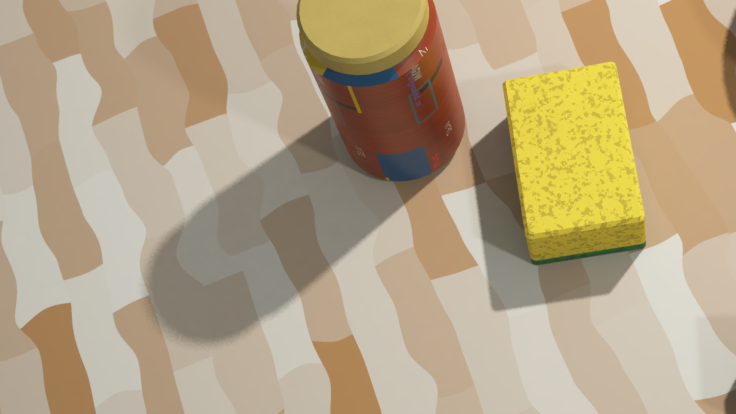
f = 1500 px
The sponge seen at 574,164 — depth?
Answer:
77.9 cm
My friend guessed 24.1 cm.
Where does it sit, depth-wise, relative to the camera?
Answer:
77.9 cm
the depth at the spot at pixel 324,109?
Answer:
86.6 cm
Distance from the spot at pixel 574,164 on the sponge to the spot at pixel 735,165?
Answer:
9.3 cm
